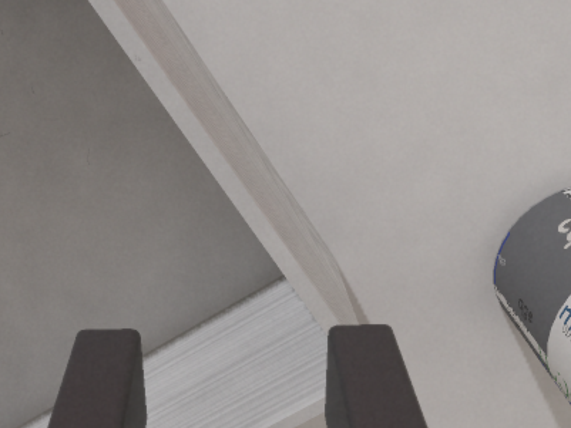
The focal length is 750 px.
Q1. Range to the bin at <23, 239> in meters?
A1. 0.263m, roughly.

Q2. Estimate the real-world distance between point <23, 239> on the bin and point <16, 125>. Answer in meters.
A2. Looks like 0.043m.

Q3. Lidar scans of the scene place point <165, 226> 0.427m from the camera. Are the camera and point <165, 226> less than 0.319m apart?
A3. No

